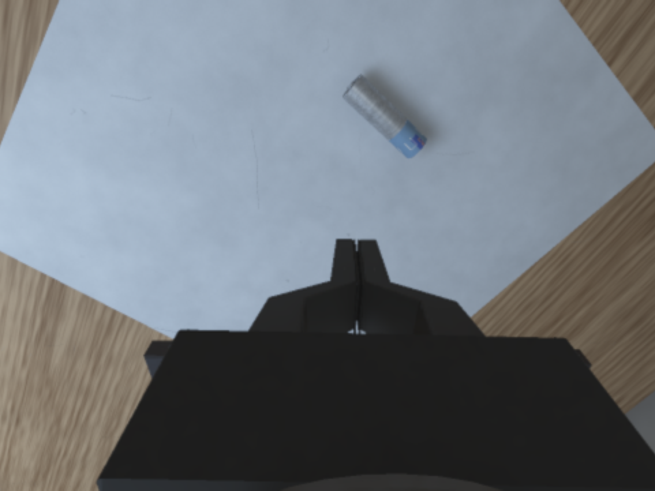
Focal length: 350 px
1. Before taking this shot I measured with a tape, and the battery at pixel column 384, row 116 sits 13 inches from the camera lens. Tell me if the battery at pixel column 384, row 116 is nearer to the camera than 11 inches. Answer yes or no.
No.
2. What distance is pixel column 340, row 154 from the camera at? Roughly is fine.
Approx. 15 inches.
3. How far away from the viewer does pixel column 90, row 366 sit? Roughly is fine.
Approx. 19 inches.
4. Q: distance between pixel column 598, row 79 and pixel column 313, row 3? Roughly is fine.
Approx. 11 inches.
